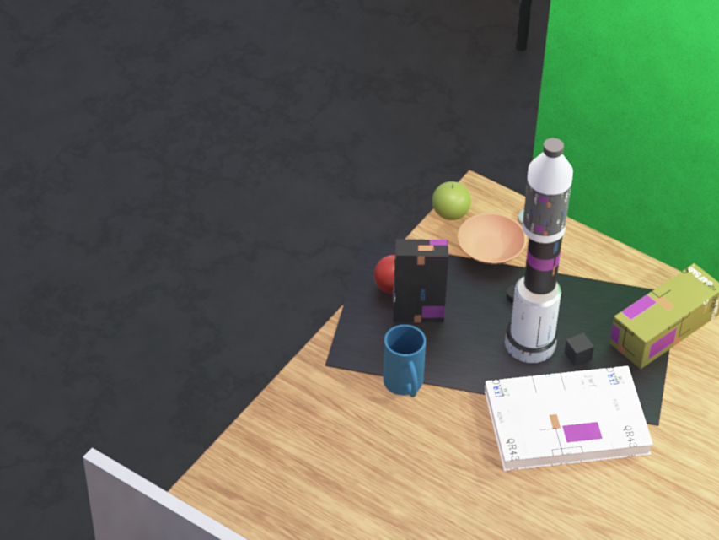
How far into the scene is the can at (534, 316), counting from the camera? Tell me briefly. Close to 304 centimeters.
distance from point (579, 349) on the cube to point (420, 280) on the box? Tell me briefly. About 29 centimeters, straight-line.
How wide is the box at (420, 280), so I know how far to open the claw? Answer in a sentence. I'd estimate 9 centimeters.
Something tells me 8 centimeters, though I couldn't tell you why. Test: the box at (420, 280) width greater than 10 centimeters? No.
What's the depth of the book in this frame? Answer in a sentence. The depth is 301 centimeters.
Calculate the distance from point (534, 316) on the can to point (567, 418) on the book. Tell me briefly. Around 17 centimeters.
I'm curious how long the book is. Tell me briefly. Around 24 centimeters long.
